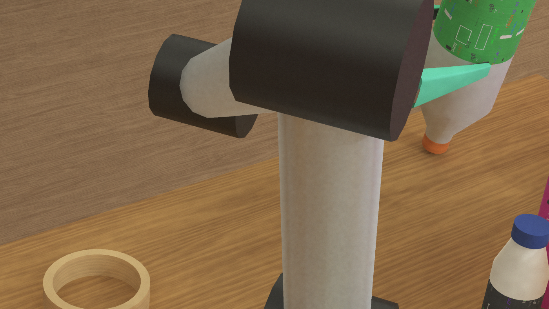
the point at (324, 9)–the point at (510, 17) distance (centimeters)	56.6
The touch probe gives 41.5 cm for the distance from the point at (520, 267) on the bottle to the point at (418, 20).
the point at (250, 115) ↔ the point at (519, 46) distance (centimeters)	233.4
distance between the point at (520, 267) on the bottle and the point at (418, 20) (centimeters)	41.5
